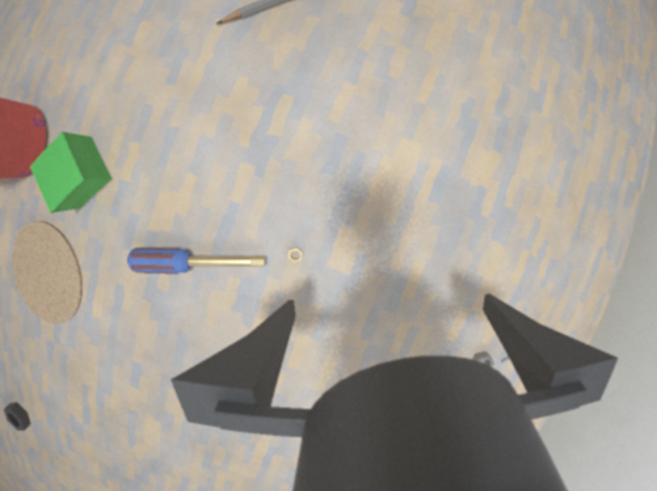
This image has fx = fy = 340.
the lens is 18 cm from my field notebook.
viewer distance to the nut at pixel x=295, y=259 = 24.4 cm
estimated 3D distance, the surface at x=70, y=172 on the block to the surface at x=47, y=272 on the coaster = 11.6 cm
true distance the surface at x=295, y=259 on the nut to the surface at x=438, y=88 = 17 cm
